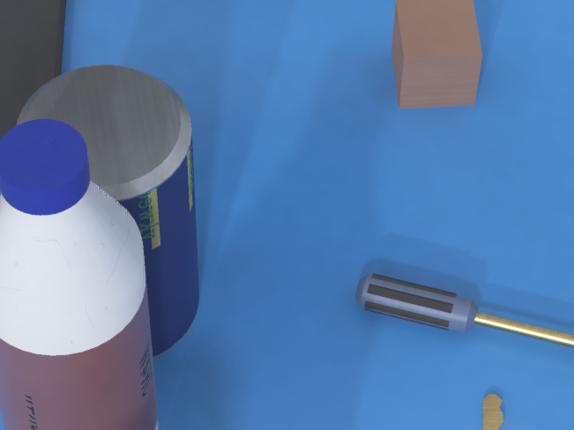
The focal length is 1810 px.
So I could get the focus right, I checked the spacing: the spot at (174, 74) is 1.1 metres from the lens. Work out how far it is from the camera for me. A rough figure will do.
That's 1.1 metres.

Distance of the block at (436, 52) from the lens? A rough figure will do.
It's 1.05 metres away.

